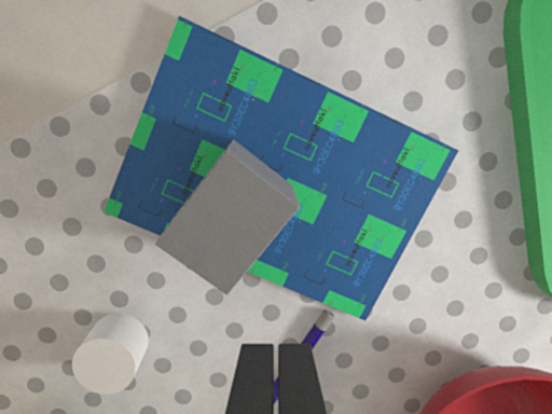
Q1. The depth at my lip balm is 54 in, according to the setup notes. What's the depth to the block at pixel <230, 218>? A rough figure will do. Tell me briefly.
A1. Somewhere near 11 in.

